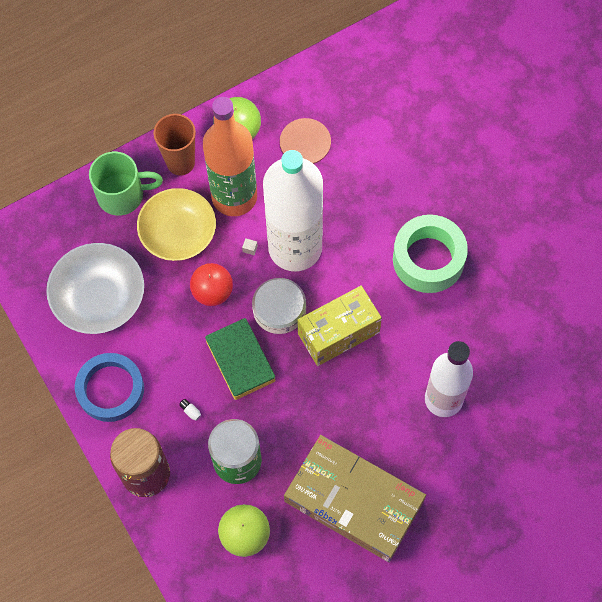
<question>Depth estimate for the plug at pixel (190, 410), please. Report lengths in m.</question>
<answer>2.05</answer>
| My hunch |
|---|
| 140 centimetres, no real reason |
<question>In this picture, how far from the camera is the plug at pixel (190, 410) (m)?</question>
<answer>2.05</answer>
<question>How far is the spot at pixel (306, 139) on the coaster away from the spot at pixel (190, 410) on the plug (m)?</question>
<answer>0.51</answer>
